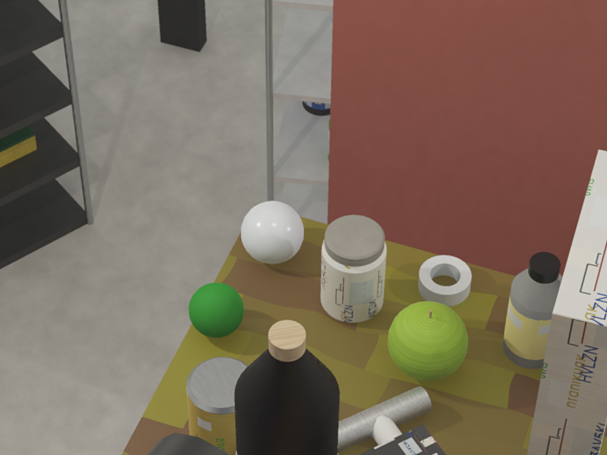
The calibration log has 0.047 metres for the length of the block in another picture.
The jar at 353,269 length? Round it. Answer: 0.1 metres
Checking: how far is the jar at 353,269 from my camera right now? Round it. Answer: 1.7 metres
